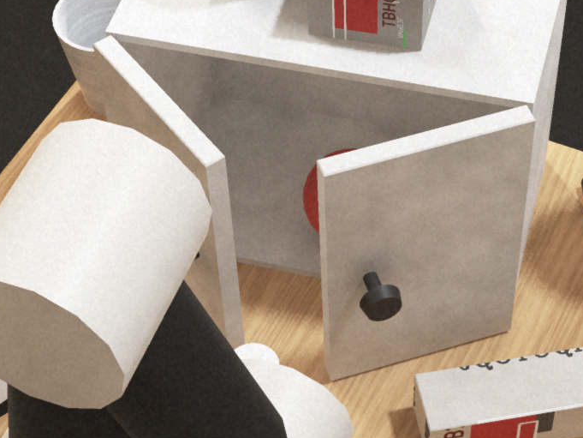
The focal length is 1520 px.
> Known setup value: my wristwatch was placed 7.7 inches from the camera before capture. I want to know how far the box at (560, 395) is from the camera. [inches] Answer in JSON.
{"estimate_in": 40.1}
